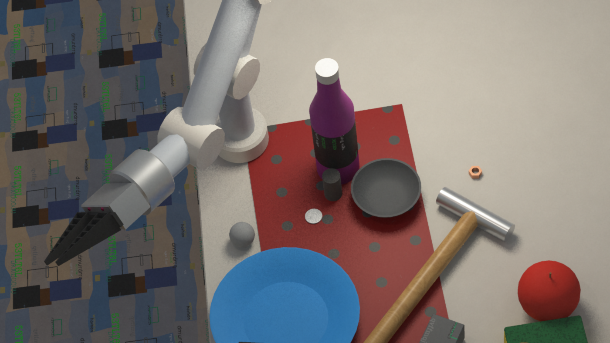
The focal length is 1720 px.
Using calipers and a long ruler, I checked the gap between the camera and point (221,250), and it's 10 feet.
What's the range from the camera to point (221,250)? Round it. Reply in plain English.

The camera is 10 feet from point (221,250).

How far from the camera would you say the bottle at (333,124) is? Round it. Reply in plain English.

It's 10 feet away.

